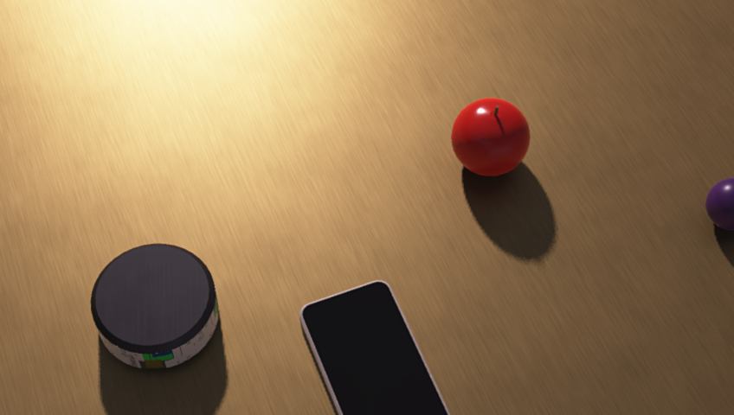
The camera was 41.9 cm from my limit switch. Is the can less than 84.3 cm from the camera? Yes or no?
Yes.
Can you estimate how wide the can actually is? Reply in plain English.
About 8.3 cm across.
